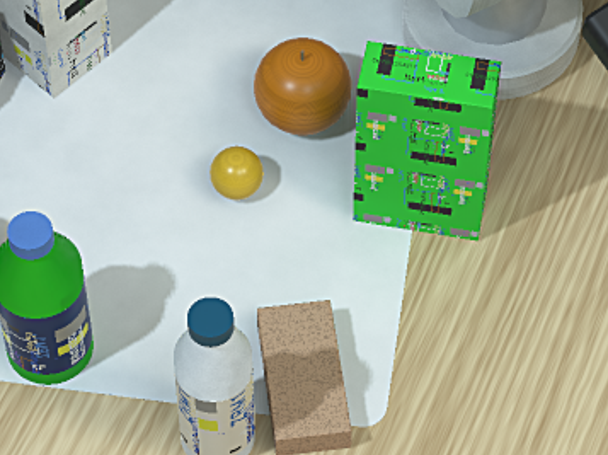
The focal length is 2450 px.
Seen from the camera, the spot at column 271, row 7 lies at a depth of 1.92 metres.
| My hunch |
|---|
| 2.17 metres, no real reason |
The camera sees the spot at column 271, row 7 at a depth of 1.92 metres.
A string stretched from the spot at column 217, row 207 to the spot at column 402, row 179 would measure 0.15 metres.
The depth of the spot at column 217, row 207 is 1.82 metres.
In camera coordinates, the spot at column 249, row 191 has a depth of 1.8 metres.
